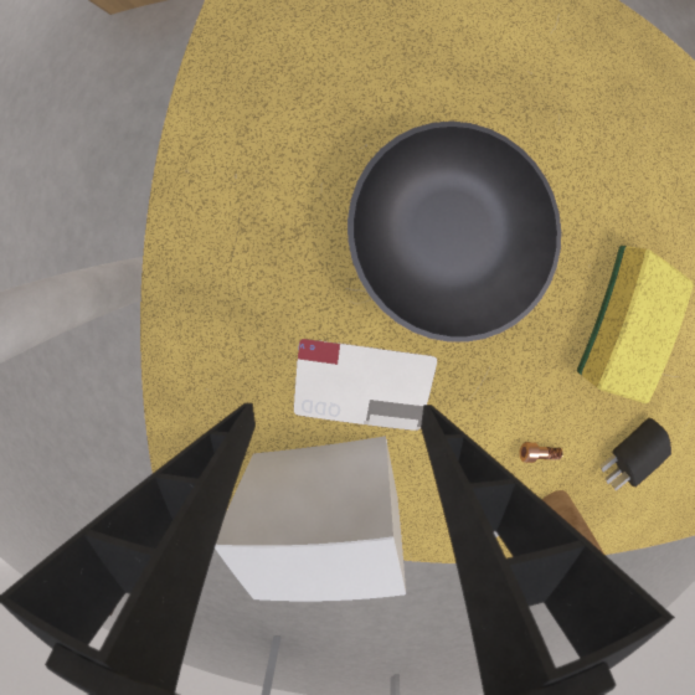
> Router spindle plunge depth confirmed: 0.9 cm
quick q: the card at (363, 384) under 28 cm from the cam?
Yes.
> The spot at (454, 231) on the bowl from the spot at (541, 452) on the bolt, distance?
Approximately 16.9 cm.
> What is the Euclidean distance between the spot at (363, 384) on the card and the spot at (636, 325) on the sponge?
Approximately 18.4 cm.
